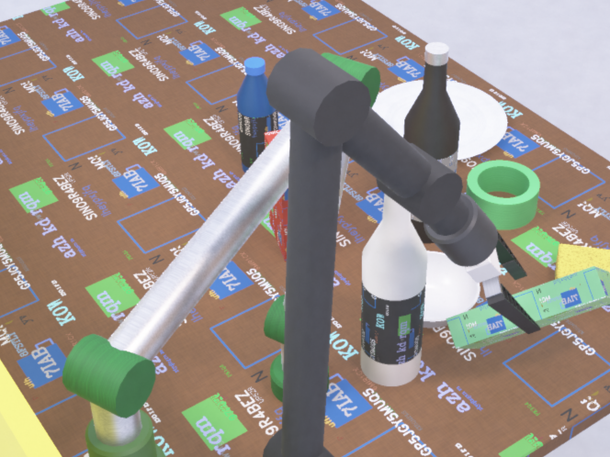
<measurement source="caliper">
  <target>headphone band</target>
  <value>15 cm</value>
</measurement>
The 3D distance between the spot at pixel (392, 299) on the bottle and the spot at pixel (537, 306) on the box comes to 16 cm.
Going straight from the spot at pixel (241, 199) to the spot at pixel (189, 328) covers 42 cm.
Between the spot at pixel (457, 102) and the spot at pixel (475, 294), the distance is 49 cm.
